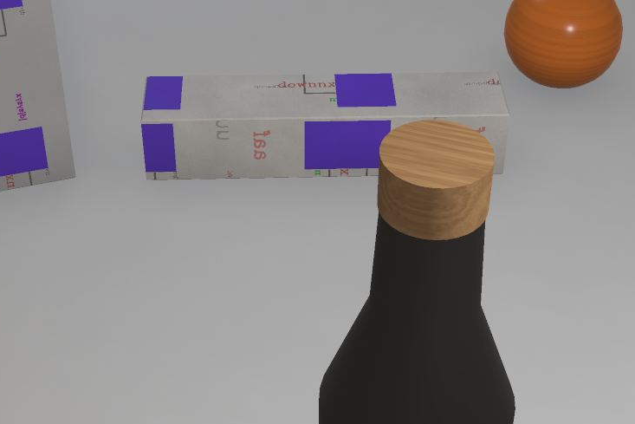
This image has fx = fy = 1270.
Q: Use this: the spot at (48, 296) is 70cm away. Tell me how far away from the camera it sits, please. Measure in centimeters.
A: 70cm
